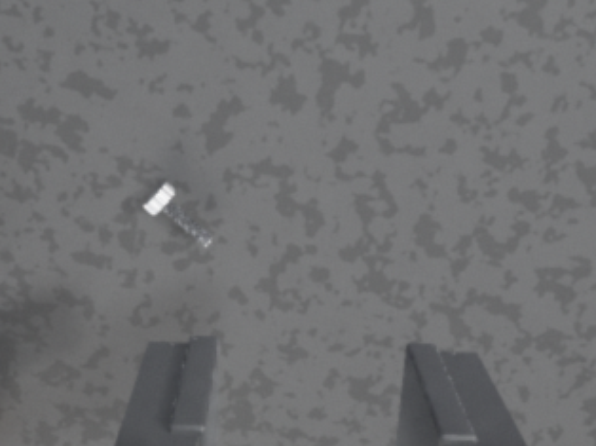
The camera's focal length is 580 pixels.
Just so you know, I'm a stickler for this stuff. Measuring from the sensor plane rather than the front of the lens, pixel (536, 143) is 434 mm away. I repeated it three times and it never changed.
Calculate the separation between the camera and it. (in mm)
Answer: 434
